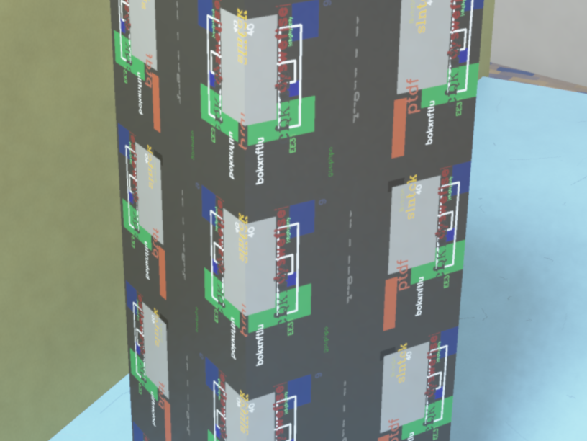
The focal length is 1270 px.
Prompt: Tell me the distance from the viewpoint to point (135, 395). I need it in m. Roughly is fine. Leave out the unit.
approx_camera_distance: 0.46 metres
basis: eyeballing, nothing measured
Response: 0.39

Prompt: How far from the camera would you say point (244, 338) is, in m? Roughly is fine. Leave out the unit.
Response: 0.32

